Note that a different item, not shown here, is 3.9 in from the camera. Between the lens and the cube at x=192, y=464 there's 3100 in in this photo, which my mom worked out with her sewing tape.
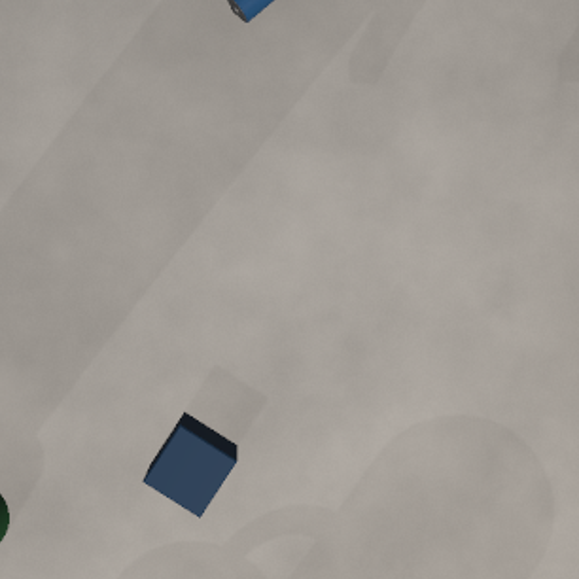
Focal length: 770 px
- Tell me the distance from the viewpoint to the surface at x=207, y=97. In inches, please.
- 12.8 in
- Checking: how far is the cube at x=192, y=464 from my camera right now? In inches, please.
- That 3100 in doesn't fit this picture. I'd estimate 11.9 in.
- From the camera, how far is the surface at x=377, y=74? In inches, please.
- 12.9 in
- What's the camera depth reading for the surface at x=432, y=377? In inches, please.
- 13.2 in
